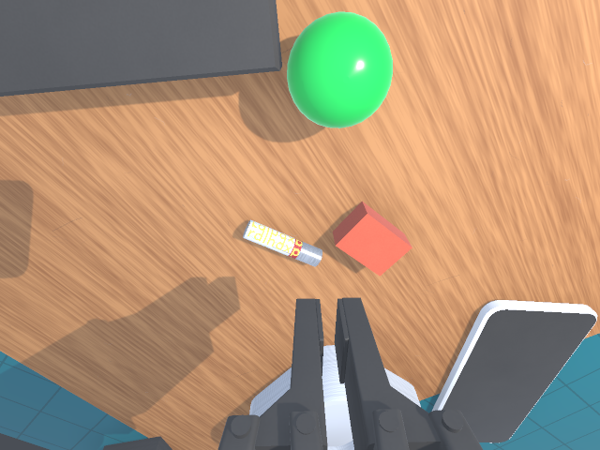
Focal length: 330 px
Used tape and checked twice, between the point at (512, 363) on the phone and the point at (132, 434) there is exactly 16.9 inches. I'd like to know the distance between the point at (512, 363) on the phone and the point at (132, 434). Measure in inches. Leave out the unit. 16.9
